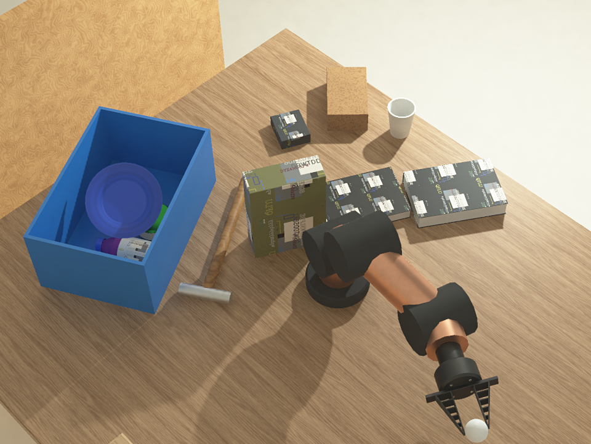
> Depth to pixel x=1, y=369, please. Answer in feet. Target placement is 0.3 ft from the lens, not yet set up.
Around 7 ft.
